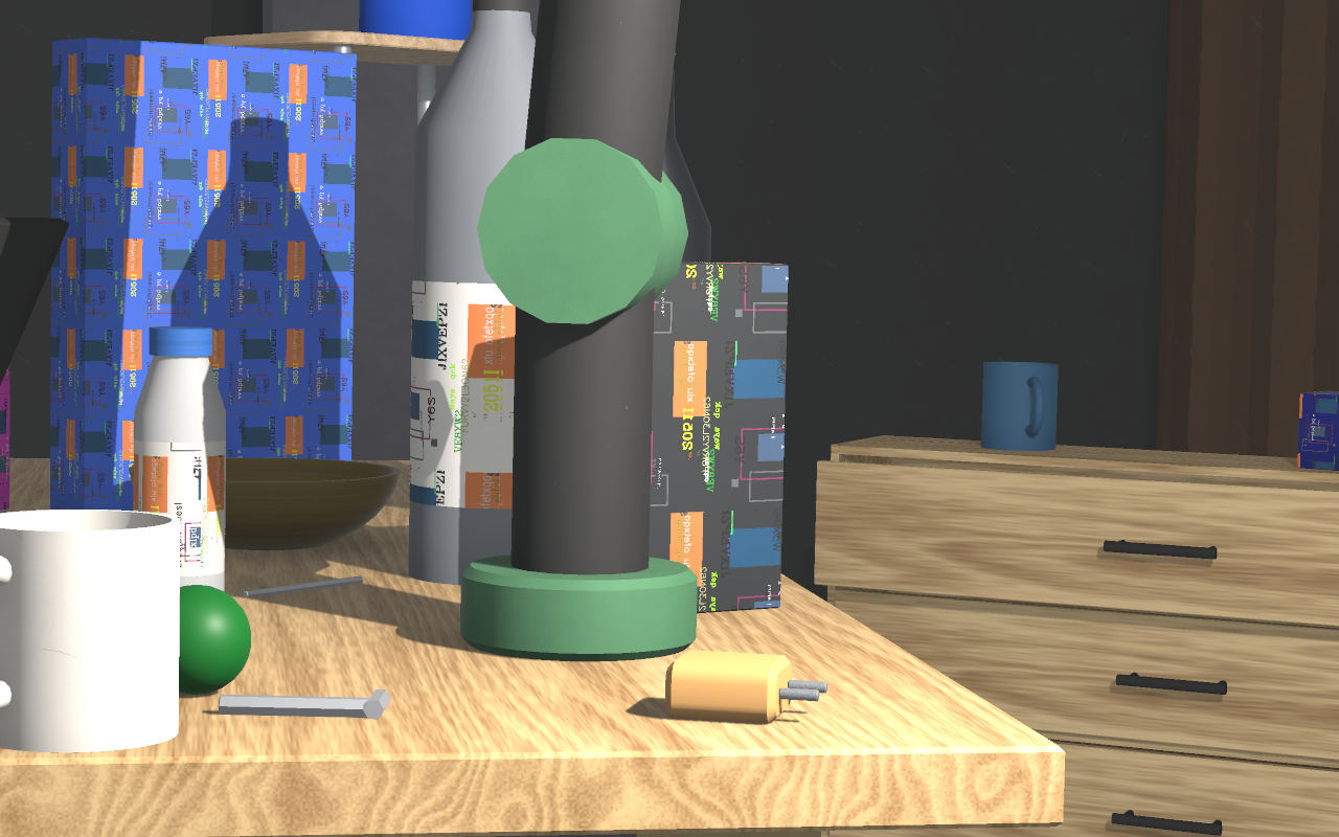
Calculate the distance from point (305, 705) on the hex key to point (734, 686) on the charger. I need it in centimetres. Around 16.1 cm, point to point.
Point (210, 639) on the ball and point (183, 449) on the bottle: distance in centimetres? About 26.4 cm apart.
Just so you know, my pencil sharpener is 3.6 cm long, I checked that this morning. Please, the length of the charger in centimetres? Looks like 6.1 cm.
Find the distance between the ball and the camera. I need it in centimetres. 105.5 cm from the camera.
